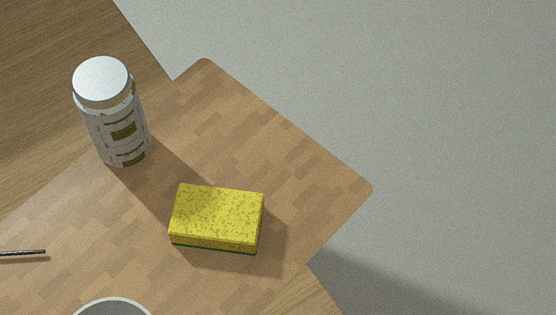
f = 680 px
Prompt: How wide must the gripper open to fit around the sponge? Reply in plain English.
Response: Roughly 6.6 cm.

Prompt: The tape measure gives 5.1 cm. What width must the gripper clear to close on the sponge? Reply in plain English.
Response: The answer is 5.1 cm.

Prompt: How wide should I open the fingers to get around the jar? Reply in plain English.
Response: 4.7 cm

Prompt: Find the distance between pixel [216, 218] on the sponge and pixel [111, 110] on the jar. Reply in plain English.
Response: It comes to 11.9 cm.

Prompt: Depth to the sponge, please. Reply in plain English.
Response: It's 54.8 cm away.

